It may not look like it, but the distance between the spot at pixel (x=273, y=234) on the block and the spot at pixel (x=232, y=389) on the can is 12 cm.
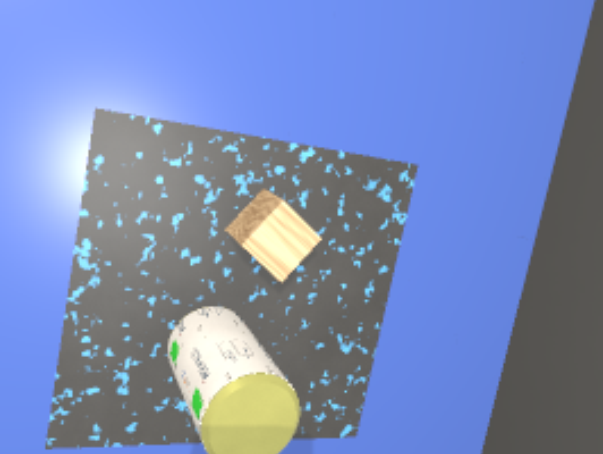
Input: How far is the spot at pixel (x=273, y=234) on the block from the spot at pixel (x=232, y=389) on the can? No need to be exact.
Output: 12 cm
